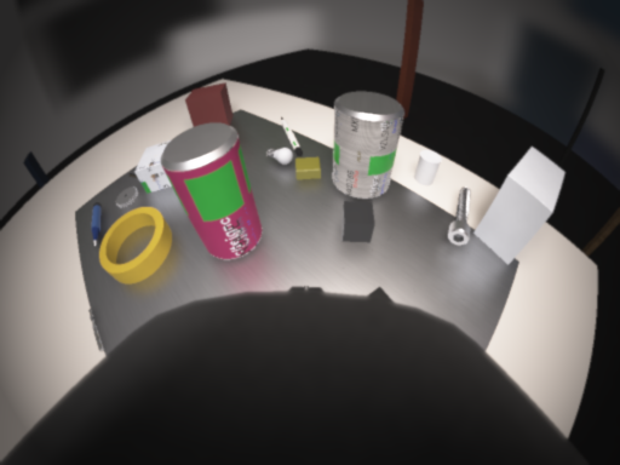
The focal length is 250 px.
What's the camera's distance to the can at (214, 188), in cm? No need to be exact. about 18 cm
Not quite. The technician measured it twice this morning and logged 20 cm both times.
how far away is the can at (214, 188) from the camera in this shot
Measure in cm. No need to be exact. 20 cm
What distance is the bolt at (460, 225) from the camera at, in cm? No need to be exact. about 27 cm
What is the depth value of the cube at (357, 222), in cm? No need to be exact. about 27 cm
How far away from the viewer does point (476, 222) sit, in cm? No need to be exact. about 31 cm
